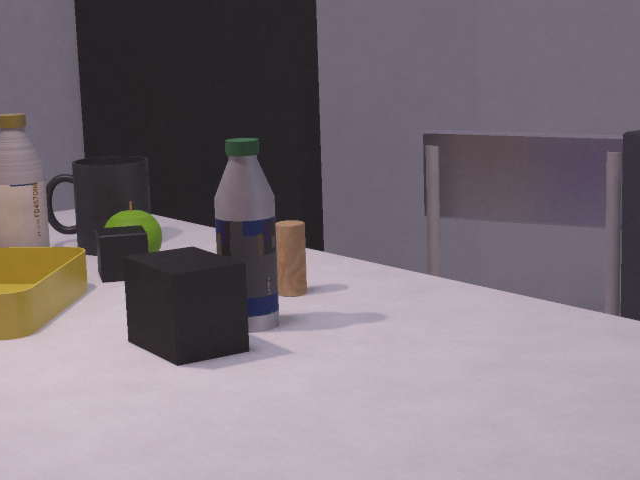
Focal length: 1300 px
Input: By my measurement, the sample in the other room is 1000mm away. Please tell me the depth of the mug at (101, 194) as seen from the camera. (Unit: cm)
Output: About 153.8 cm.
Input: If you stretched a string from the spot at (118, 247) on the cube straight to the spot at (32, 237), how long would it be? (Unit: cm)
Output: It comes to 9.6 cm.
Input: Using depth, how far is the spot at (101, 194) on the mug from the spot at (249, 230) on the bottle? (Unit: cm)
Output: 42.3 cm or so.
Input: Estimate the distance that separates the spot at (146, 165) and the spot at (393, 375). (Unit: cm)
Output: I get 62.7 cm.
